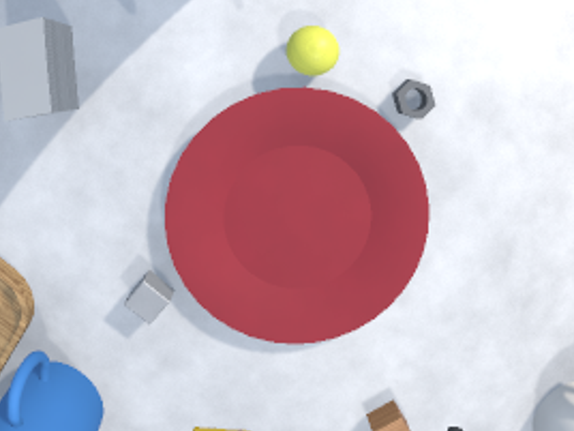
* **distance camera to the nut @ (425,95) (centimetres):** 34.6
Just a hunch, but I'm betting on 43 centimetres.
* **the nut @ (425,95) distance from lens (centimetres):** 34.6
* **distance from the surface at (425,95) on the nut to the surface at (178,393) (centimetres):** 31.2
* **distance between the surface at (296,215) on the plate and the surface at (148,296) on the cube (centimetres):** 12.4
